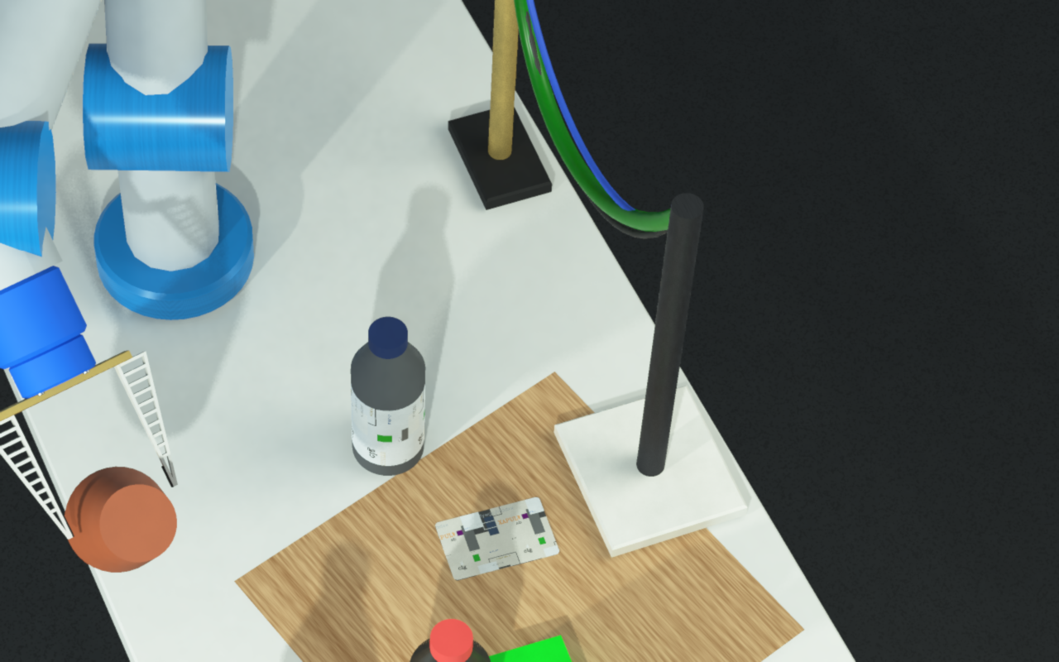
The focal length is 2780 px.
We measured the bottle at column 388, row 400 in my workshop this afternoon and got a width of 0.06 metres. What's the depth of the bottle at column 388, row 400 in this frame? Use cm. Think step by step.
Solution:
True size ≈ 6.0 cm (your figure)
Endpoints: (351, 396), (424, 396)
Apparent size = 424 - 351 = 73 px
Distance from the camera = focal length · true size / apparent size = 2780 · 6.0 / 73 = 228.5 cm
